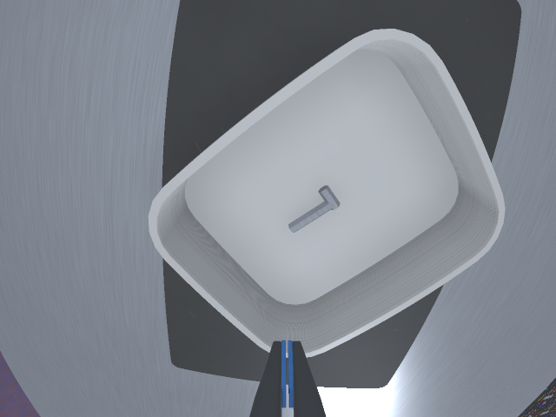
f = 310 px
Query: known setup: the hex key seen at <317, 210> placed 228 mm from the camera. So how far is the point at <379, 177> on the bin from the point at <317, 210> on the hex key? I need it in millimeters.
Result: 53 mm
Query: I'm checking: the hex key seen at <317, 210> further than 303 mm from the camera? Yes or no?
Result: no
